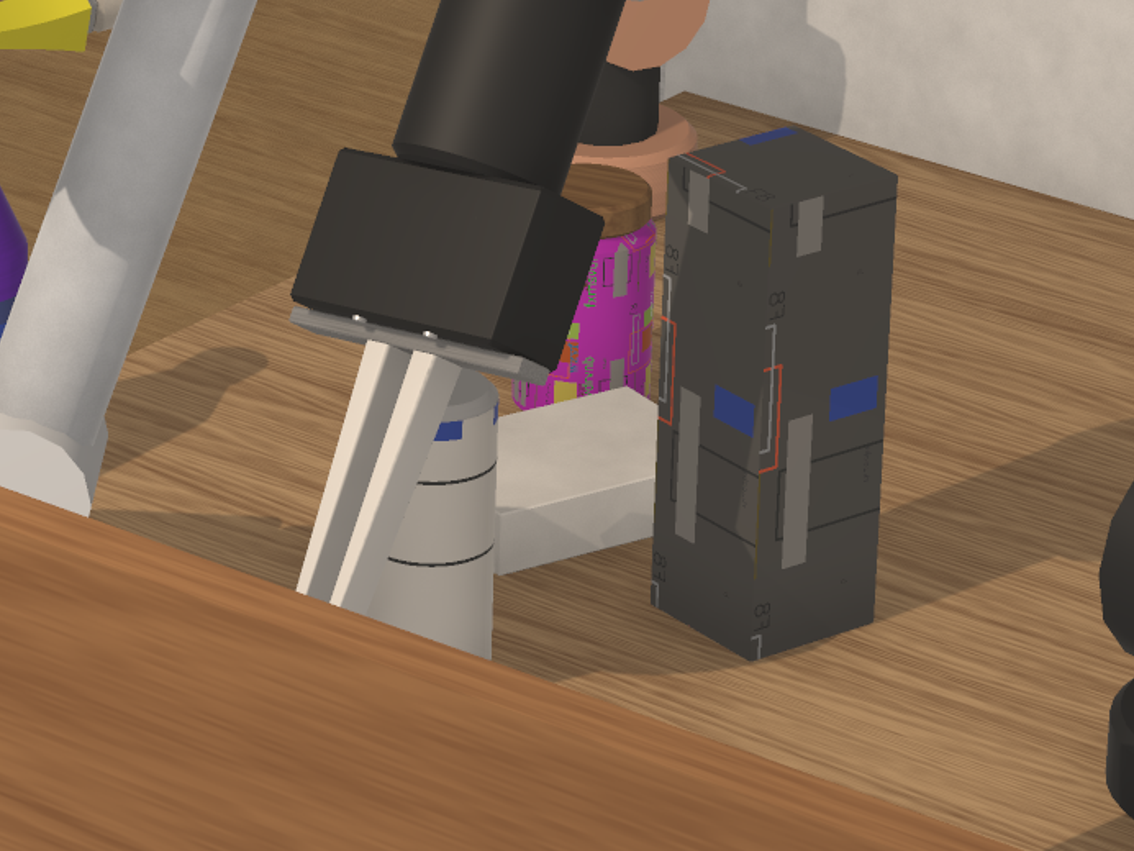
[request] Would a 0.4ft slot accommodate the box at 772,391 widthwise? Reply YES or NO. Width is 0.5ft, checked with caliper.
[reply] NO.
